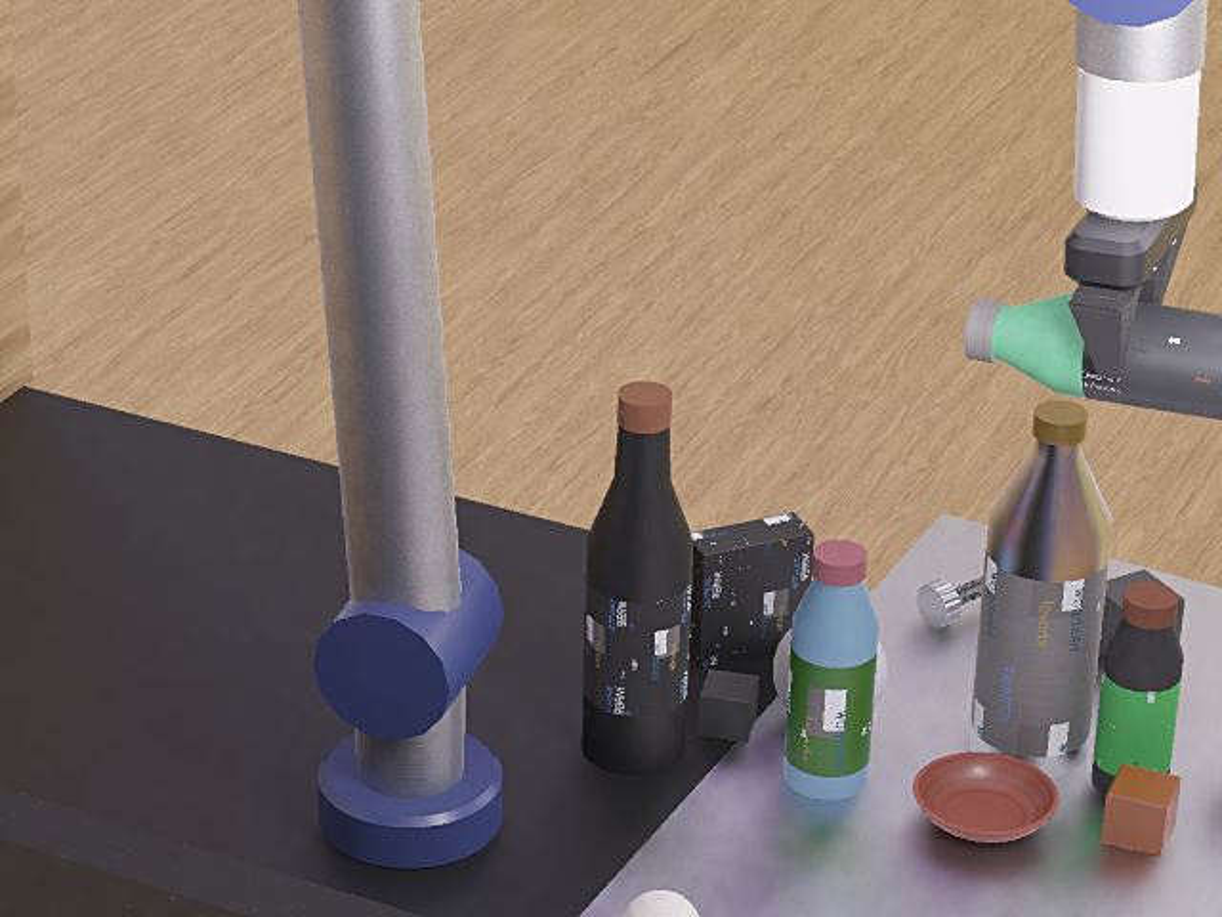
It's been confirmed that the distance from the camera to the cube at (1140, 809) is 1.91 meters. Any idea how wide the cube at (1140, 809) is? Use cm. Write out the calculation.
Depth = 191.0 cm (as stated)
Edge pixels: (1106, 802), (1175, 818)
Size in pixels = sqrt((1175 - 1106)^2 + (818 - 802)^2) = 71 px
Focal length: about 3450 px
Actual size = depth * size in pixels / focal length = 191.0 * 71 / 3450 = 3.9 cm
